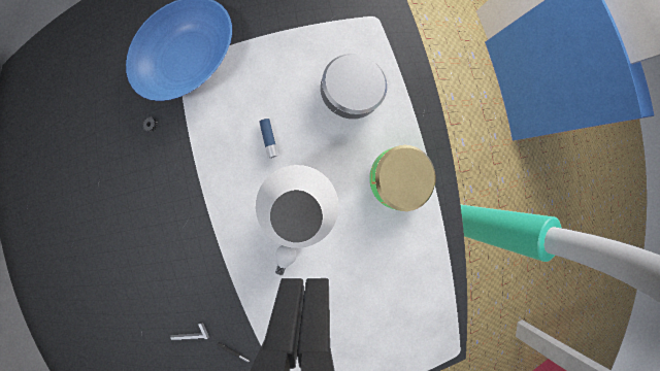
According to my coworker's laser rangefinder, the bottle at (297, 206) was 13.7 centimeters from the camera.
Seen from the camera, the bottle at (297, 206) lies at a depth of 13.7 centimeters.
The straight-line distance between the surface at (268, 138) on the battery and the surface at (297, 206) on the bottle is 18.2 centimeters.
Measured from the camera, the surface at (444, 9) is 113.6 centimeters away.
